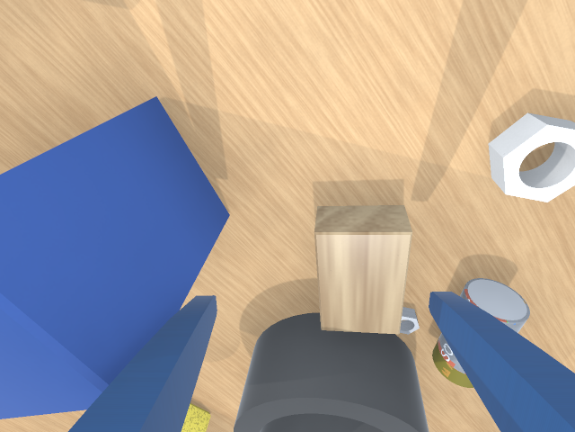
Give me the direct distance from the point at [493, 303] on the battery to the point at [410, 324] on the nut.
4.5 cm.

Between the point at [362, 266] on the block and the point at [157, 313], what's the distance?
7.9 cm.

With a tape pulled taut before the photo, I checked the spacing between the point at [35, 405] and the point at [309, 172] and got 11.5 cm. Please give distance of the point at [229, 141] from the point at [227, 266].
7.1 cm.

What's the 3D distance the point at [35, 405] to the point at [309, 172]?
11.5 cm.

